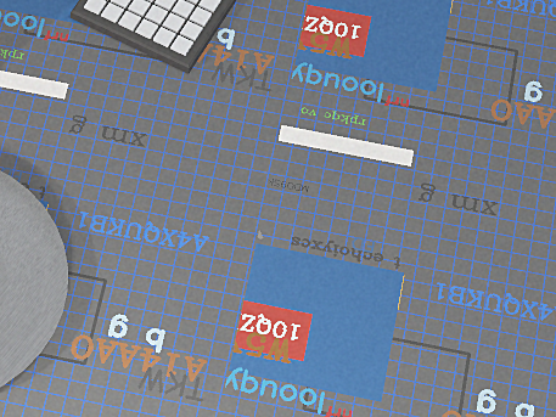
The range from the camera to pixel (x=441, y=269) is 2.1 metres.
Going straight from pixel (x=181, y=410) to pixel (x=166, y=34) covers 0.4 metres.
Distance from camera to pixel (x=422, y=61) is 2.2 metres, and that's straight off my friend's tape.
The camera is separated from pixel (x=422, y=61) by 2.2 metres.
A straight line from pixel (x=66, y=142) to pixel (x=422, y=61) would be 0.4 metres long.
